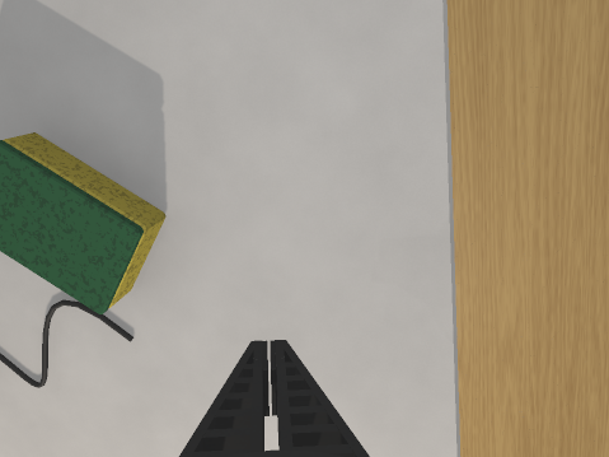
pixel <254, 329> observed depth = 311 mm.
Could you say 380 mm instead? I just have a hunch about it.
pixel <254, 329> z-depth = 311 mm.
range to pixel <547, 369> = 1137 mm.
